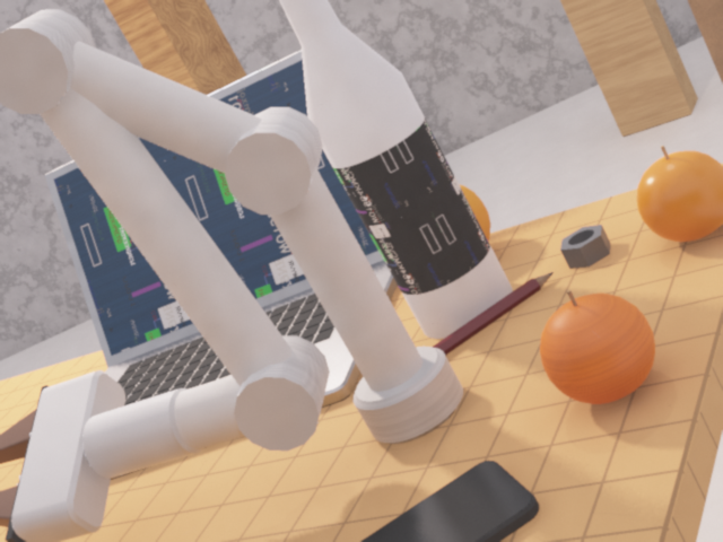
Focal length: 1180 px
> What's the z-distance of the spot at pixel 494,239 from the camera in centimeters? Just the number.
101
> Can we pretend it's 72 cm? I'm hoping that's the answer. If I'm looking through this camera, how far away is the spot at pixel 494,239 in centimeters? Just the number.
101
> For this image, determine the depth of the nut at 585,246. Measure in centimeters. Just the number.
86
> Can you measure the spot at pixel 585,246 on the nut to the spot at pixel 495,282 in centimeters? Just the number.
7
